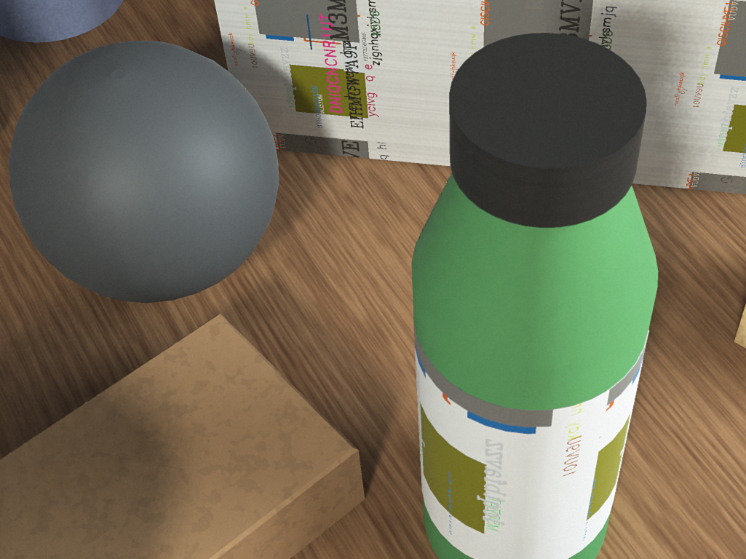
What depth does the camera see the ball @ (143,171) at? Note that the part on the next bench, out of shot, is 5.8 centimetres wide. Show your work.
Real size ≈ 6.4 cm
Opposite edges: (10, 183), (277, 159)
Size in pixels = √((277 − 10)² + (183 − 159)²) = 268 px
Focal length ≈ 1200 px
Depth = focal length × real size / size in pixels = 1200 × 6.4 / 268 = 28.7 cm
